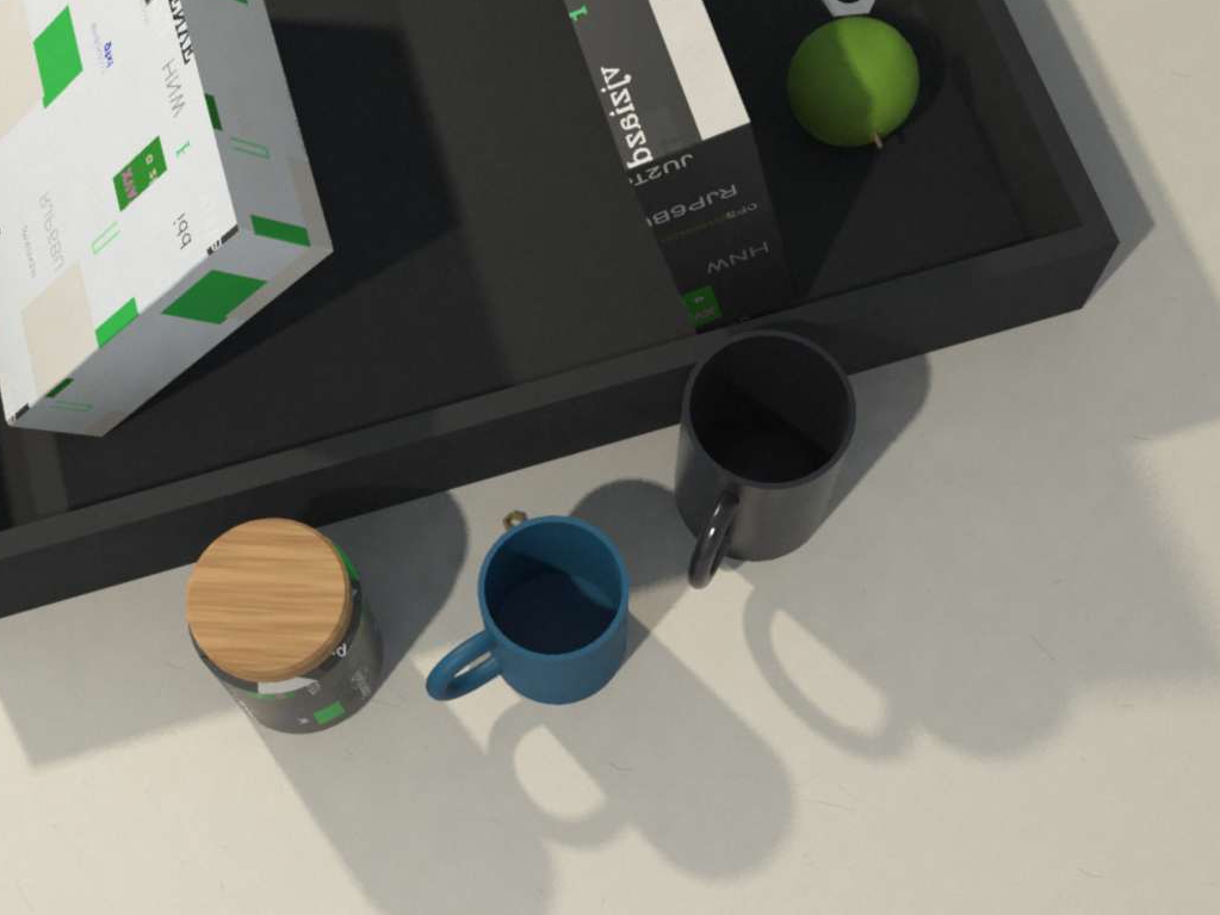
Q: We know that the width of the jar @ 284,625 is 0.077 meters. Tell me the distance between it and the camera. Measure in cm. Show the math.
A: True size ≈ 7.7 cm (from the question)
Edge pixels: (219, 681), (354, 569)
Size in the image = √((354 - 219)² + (681 - 569)²) = 175 px
Focal length ≈ 1760 px
Depth = focal length · true size / size in the image = 1760 · 7.7 / 175 = 77.4 cm
